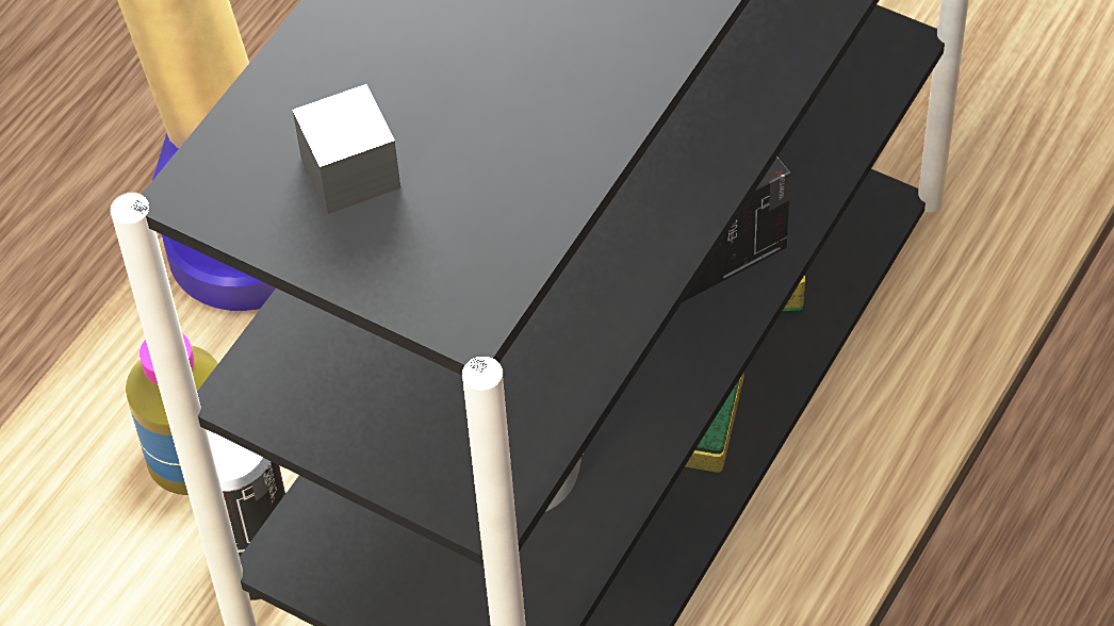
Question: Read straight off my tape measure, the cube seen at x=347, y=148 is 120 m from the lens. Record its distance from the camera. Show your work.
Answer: 120 m can't be right, so I'll go by the picture.
Real size ≈ 3.9 cm
Endpoints: (305, 163), (390, 133)
Size in the image = √((390 - 305)² + (163 - 133)²) = 90 px
Focal length ≈ 2740 px
Depth = focal length × real size / size in the image = 2740 × 3.9 / 90 = 118.7 cm
